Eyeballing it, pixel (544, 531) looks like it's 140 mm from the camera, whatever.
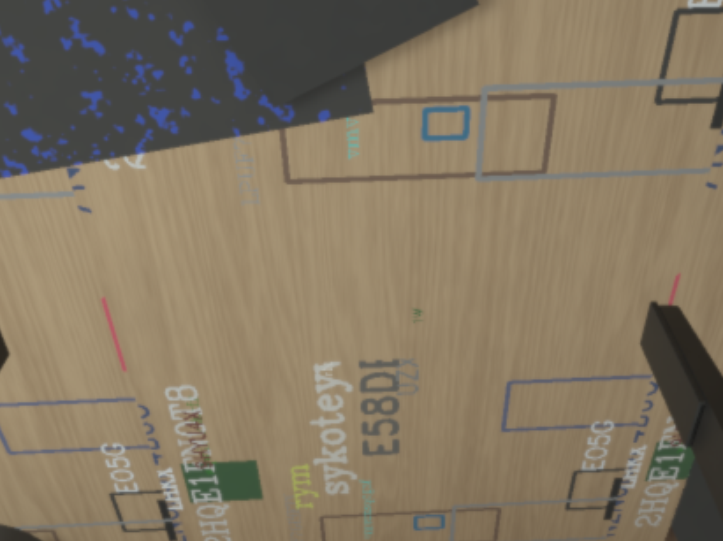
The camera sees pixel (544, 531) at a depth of 554 mm.
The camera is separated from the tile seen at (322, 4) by 311 mm.
